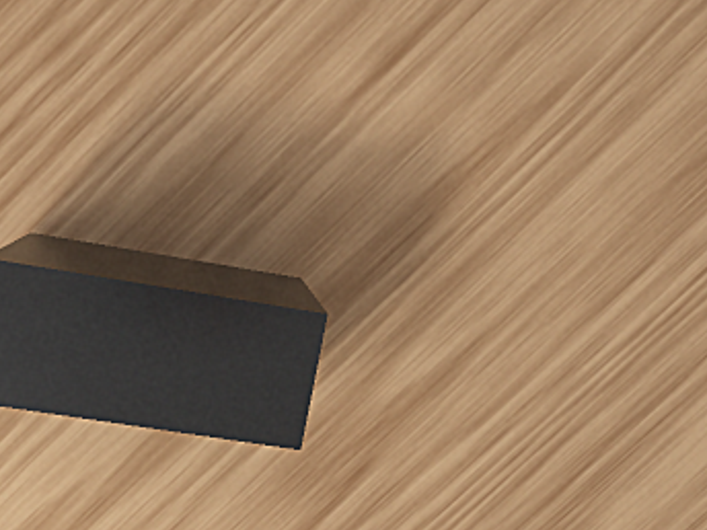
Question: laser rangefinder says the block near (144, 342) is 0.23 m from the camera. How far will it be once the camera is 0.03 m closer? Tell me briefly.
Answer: That would be 0.2 m.

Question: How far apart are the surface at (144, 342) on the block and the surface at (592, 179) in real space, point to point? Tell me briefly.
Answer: I get 0.18 m.

